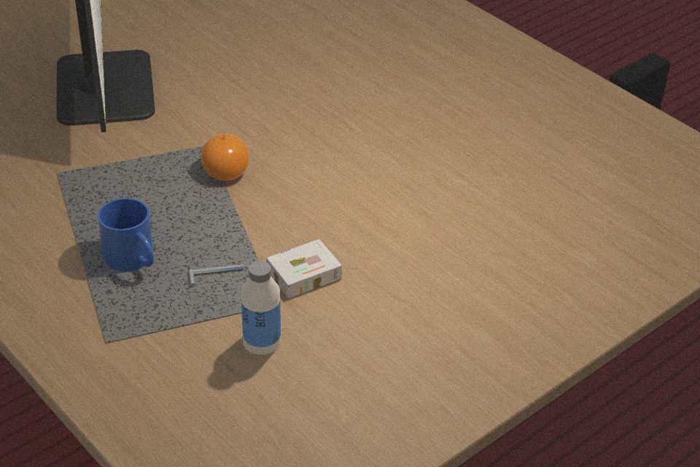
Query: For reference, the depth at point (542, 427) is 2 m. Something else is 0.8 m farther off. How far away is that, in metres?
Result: 2.8 m.
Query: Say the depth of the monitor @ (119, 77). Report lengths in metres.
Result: 1.7 m.
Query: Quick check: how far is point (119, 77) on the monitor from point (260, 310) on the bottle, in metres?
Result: 0.56 m.
